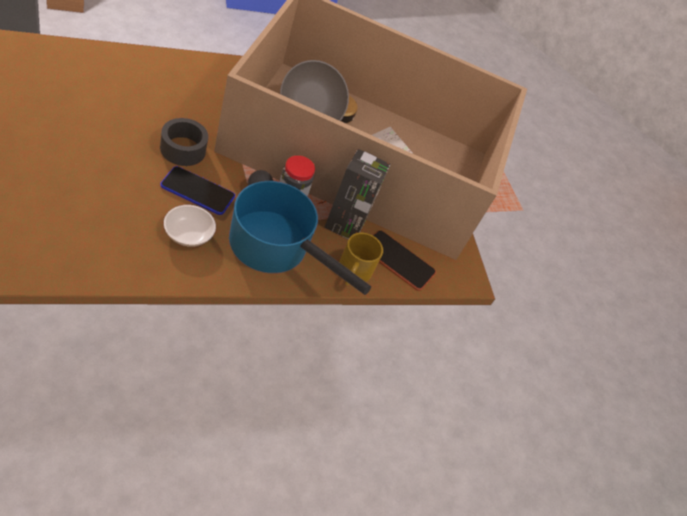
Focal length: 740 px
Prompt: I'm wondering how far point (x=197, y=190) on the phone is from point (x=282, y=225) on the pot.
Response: Around 0.2 m.

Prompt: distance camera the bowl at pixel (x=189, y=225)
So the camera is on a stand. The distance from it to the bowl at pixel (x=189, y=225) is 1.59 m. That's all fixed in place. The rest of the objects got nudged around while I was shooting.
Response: 1.59 m.

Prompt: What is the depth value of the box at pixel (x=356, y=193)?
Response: Depth: 1.58 m.

